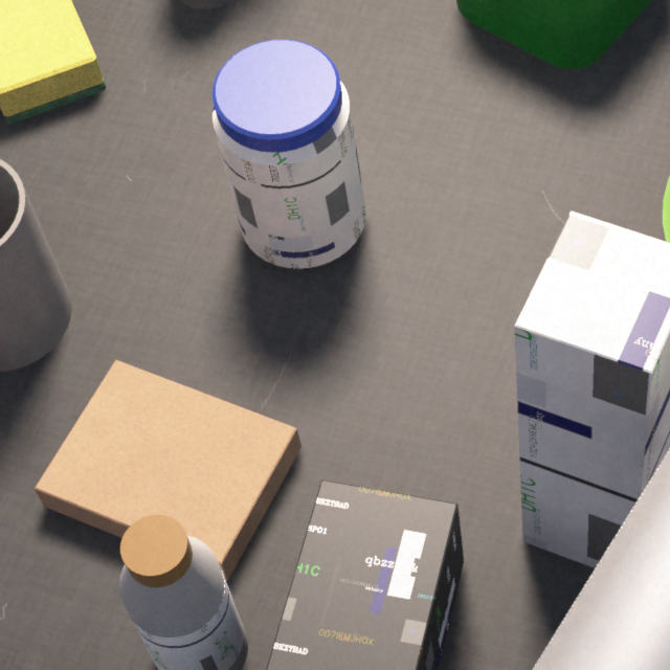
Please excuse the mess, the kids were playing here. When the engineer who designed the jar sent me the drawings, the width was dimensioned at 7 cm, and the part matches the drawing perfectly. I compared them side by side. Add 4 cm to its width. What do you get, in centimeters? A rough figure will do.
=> 11 cm
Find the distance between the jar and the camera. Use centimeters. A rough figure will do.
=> 91 cm
